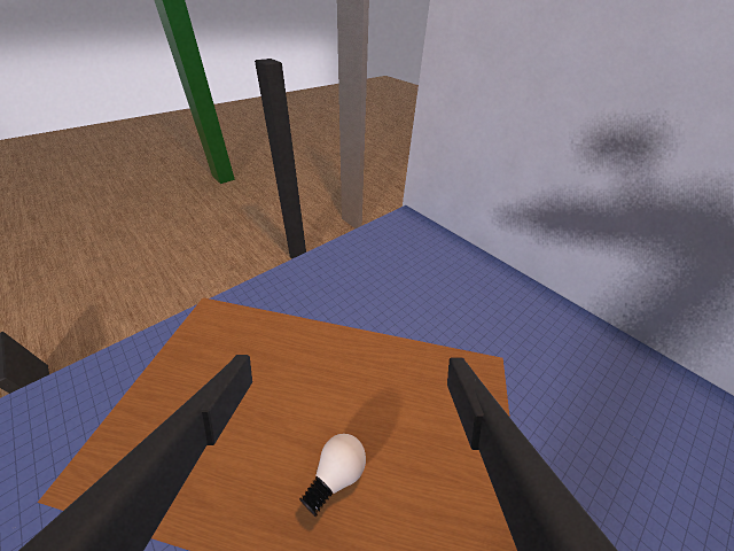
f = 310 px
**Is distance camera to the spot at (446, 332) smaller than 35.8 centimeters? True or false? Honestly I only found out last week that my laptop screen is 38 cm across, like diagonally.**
False.

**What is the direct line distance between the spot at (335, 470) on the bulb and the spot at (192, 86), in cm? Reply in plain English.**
Estimated: 251.4 centimeters.

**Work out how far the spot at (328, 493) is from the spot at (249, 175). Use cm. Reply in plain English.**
Straight line: 274.8 centimeters.

